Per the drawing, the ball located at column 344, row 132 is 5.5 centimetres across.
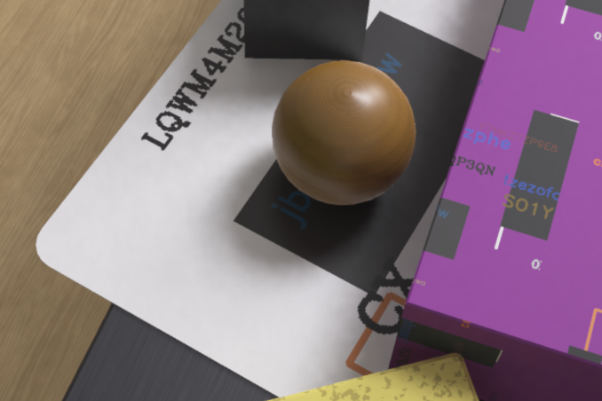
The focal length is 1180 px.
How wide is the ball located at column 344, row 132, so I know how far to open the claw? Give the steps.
True size = 5.5 cm (as stated)
There's nothing to calculate: the width is 5.5 cm.
